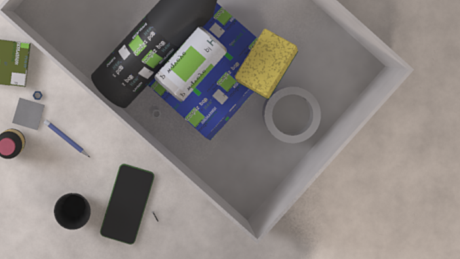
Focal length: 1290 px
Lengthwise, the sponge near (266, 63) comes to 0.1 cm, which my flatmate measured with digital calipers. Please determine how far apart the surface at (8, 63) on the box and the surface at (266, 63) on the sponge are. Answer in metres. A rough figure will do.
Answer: Just about 0.5 m.
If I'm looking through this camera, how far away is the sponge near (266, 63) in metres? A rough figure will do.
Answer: 2.3 m, roughly.
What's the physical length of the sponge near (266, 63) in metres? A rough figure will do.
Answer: Roughly 0.1 m. The 0.1 cm figure must have the wrong number or unit.
